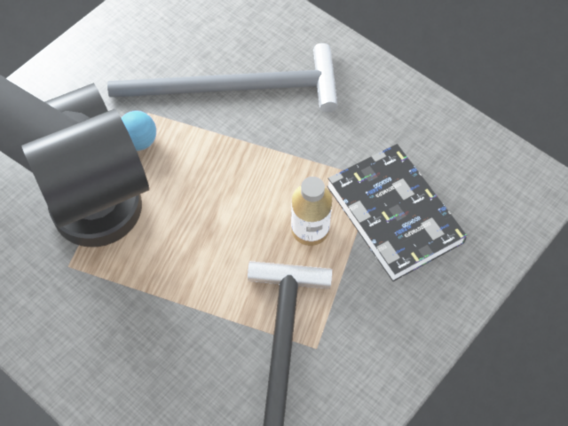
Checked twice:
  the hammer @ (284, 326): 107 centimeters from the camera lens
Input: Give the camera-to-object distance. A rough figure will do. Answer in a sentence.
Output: Along the camera's viewing axis, the hammer @ (284, 326) is 107 centimeters out.
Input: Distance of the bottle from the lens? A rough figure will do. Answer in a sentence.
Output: The camera is separated from the bottle by 108 centimeters.
